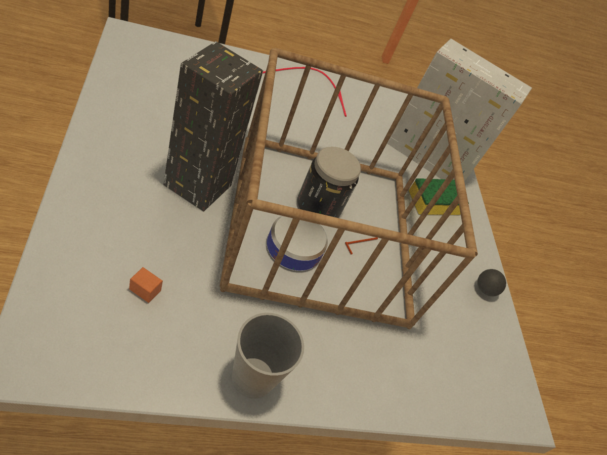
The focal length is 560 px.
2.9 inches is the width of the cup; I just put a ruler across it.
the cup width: 2.9 inches.
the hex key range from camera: 25.5 inches.
